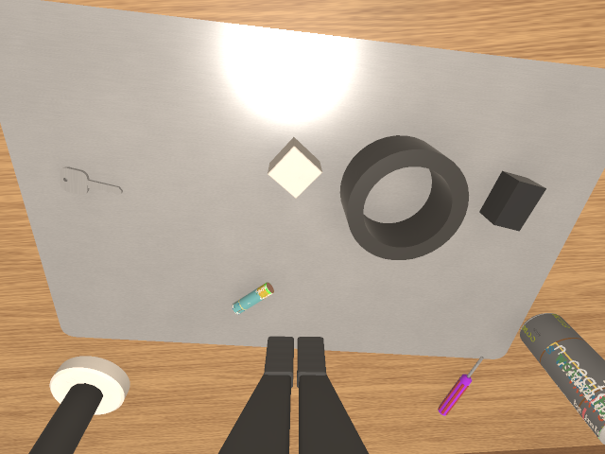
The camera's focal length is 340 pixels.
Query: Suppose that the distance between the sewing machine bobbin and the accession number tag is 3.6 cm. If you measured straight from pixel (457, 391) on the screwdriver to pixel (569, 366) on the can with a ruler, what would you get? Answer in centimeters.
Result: roughly 14.9 cm
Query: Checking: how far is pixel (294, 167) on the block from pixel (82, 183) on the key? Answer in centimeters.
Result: roughly 20.2 cm
